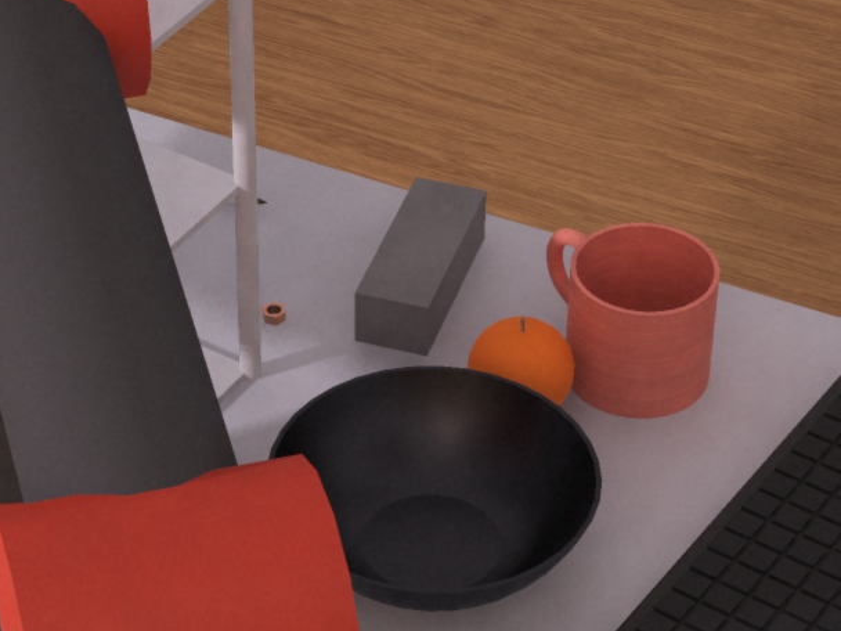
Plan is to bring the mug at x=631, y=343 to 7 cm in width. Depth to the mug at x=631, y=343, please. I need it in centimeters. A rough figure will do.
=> 168
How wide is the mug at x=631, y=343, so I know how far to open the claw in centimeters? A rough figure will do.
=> 8
